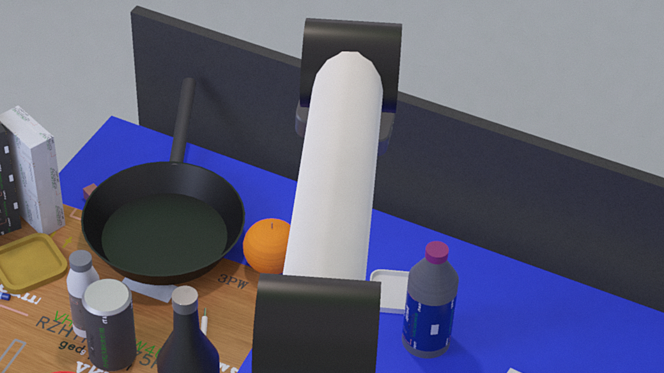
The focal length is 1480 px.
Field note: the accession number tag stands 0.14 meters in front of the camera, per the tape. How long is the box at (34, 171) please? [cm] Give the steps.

Distance ≈ 214.6 cm
Edge pixels: (21, 108), (49, 233)
Apparent span = √((49 - 21)² + (233 - 108)²) = 128 px
True span = distance × apparent span / focal length = 214.6 × 128 / 1480 = 18.6 cm
